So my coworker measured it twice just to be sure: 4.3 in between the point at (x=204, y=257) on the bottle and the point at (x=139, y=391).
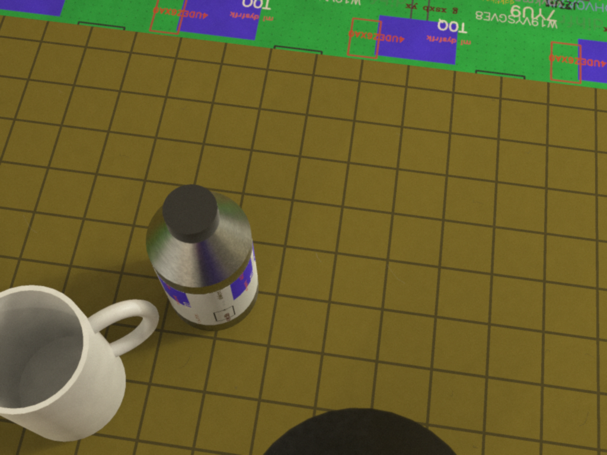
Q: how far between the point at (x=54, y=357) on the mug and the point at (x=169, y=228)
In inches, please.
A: 5.2 in
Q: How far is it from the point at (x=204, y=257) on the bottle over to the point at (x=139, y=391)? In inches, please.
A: 4.3 in
